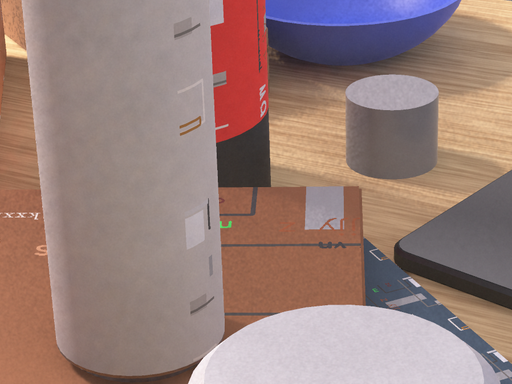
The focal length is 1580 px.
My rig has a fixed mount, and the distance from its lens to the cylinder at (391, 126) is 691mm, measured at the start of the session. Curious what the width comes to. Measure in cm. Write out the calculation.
Distance ≈ 69.1 cm (your figure)
Opposite edges: (345, 127), (437, 127)
Span in the image = 437 - 345 = 92 px
True span = distance * span in the image / focal length = 69.1 * 92 / 1580 = 4.0 cm
